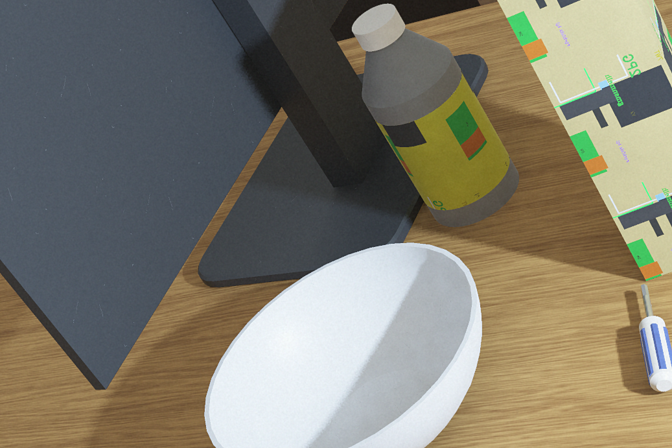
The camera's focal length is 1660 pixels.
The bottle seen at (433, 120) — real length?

0.152 metres.

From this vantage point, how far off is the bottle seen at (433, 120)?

1.018 metres.

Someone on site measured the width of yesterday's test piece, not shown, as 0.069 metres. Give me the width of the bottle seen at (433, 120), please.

0.062 metres.

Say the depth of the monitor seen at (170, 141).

1.025 metres.

